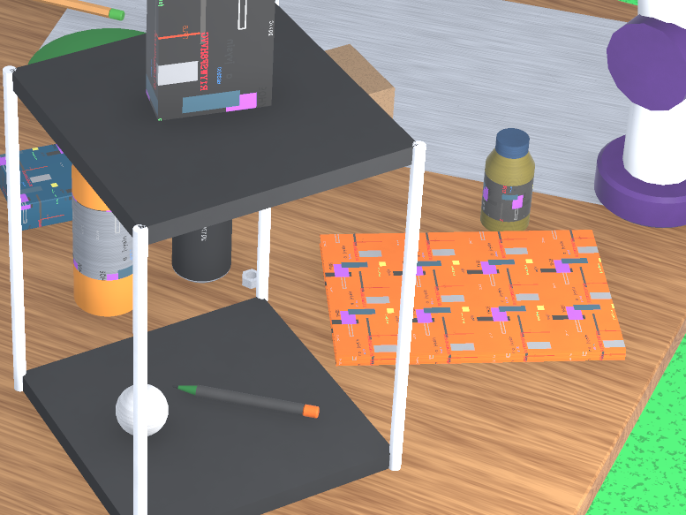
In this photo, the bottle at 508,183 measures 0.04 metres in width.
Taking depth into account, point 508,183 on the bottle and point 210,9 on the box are 0.47 metres apart.
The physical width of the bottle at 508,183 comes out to 0.04 metres.
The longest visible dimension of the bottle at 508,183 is 0.09 metres.
